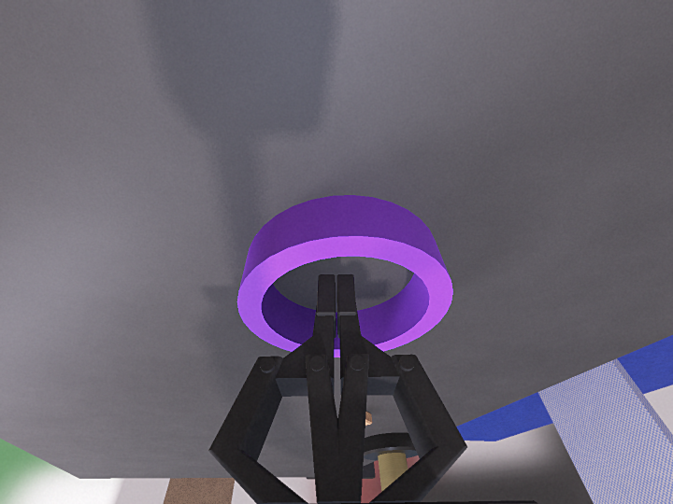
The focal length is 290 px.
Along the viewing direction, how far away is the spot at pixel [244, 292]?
roughly 11.9 centimetres
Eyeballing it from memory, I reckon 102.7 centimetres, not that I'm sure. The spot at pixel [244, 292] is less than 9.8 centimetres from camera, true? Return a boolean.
false
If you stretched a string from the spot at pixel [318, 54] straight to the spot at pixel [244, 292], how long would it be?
roughly 8.8 centimetres
